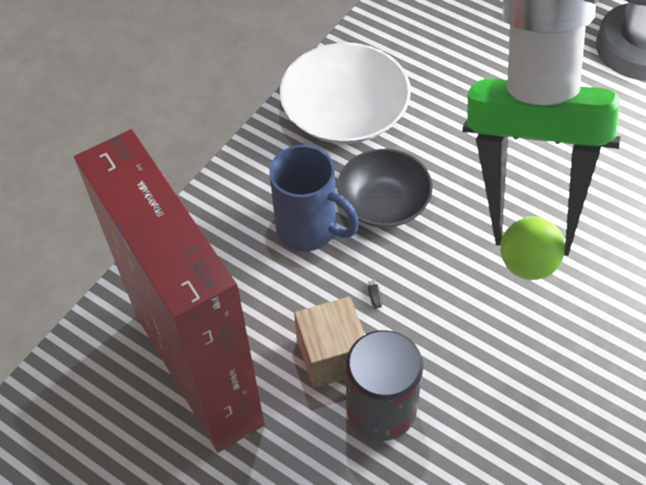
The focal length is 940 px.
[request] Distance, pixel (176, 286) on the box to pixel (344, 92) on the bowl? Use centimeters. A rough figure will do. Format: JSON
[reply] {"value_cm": 56}
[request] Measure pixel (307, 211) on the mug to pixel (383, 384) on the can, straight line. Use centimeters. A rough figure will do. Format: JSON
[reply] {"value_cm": 23}
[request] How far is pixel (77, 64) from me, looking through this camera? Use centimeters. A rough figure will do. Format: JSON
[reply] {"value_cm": 232}
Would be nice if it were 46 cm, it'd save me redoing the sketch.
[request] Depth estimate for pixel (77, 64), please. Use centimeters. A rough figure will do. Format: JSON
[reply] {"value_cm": 232}
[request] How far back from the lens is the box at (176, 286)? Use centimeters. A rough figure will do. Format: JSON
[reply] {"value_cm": 74}
